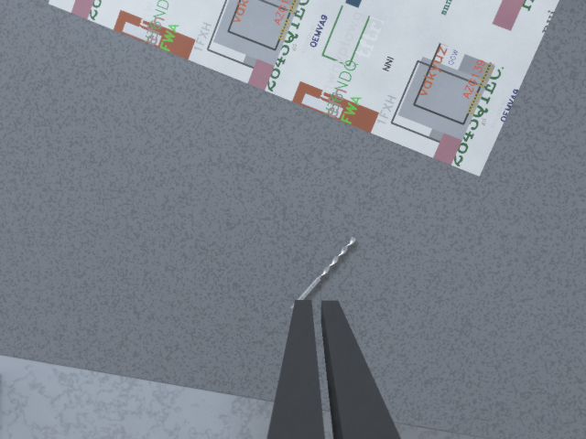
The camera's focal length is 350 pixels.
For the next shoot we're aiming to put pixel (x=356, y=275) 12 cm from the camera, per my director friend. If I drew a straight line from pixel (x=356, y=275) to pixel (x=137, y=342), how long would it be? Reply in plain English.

I get 15 cm.

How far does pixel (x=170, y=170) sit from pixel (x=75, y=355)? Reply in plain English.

Straight line: 14 cm.

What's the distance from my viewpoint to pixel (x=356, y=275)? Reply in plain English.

The depth is 22 cm.

